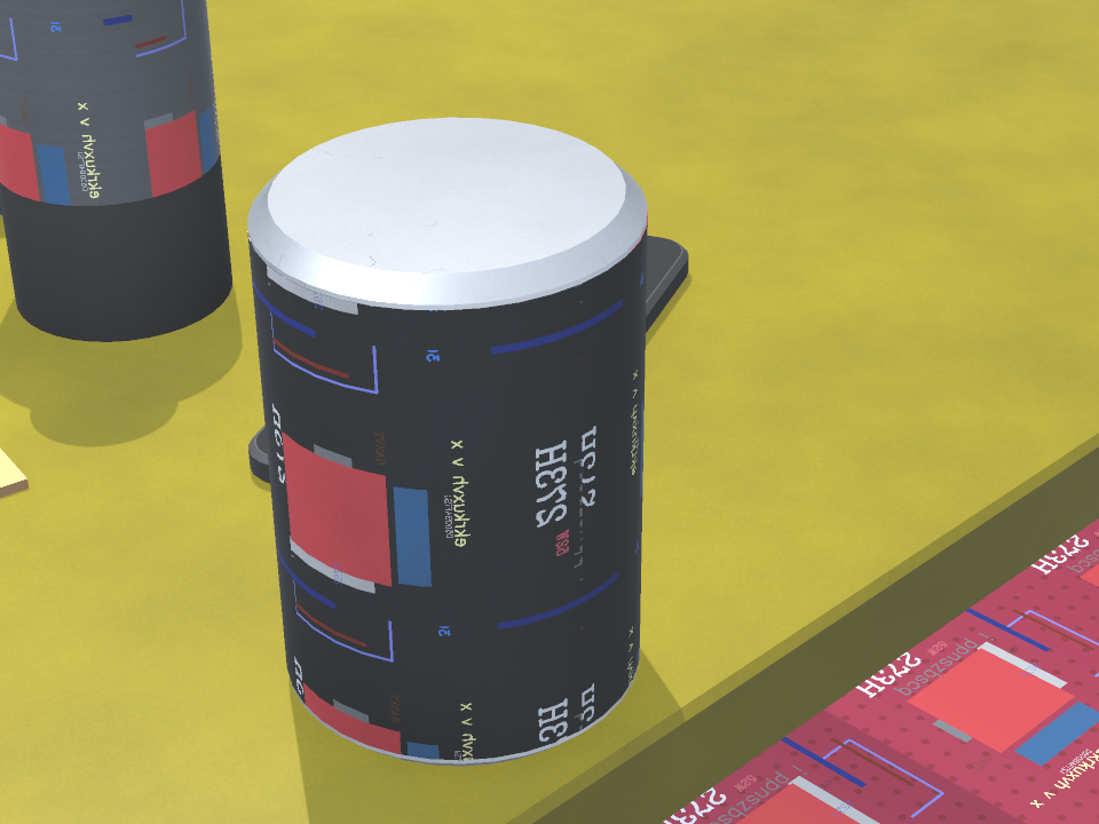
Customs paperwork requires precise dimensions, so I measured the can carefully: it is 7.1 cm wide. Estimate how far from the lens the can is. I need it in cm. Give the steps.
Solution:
Real size ≈ 7.1 cm (from the question)
Edge pixels: (267, 442), (642, 442)
Apparent size = 642 - 267 = 375 px
Focal length ≈ 2230 px
Distance from the camera = focal length × real size / apparent size = 2230 × 7.1 / 375 = 42.2 cm
